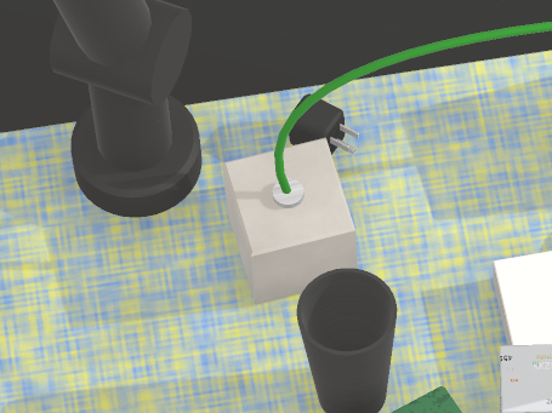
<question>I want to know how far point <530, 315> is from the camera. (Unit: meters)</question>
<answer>About 3.1 meters</answer>
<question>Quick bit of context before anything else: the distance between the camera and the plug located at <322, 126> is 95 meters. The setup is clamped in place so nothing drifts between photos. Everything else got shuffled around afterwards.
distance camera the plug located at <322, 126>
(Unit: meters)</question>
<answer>About 3.1 meters, going by the photo. Is 95 meters a typo?</answer>
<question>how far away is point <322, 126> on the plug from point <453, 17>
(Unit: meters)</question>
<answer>About 0.6 meters</answer>
